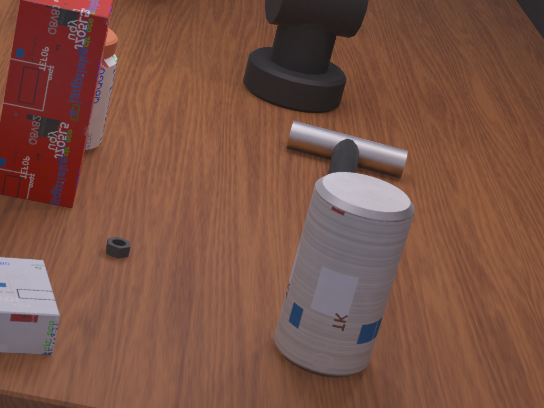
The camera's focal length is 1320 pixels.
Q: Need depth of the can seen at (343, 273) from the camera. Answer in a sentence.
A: The camera is 0.829 metres from the can seen at (343, 273).
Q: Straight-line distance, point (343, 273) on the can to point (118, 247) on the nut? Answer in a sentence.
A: That's roughly 0.193 metres.
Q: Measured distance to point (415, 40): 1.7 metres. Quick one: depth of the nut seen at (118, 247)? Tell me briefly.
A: 0.94 metres from the camera.
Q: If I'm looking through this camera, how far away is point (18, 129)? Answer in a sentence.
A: The depth is 0.973 metres.
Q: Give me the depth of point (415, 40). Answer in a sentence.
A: It's 1.7 metres away.
